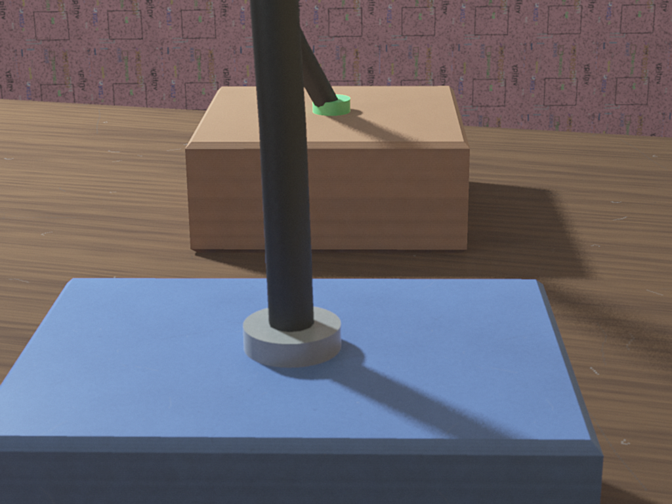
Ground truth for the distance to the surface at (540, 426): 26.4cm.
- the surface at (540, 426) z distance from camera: 26.4cm
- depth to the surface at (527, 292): 33.8cm
